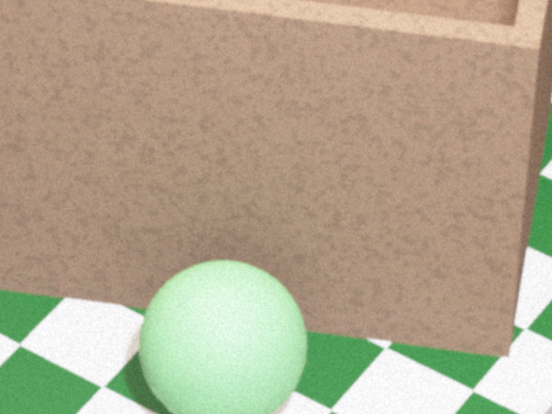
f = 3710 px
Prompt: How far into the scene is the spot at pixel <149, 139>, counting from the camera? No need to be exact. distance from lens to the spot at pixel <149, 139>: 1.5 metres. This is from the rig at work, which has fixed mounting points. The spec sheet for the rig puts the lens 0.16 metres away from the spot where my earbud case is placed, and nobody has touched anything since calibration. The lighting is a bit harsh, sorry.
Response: 1.5 metres.

